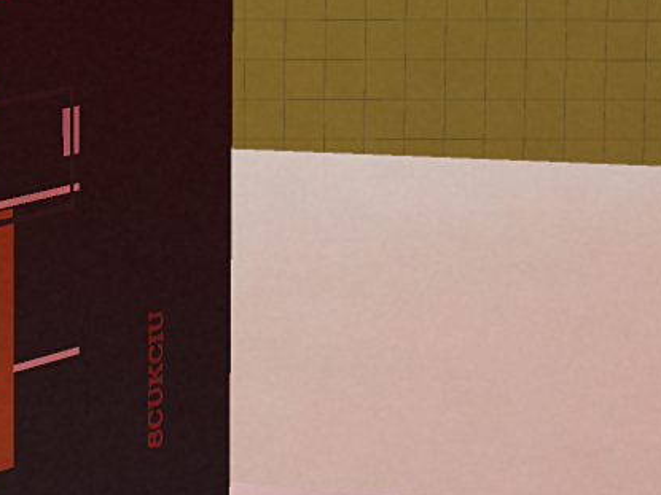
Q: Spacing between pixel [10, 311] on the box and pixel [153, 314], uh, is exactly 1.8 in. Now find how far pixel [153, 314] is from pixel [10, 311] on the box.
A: 1.8 in
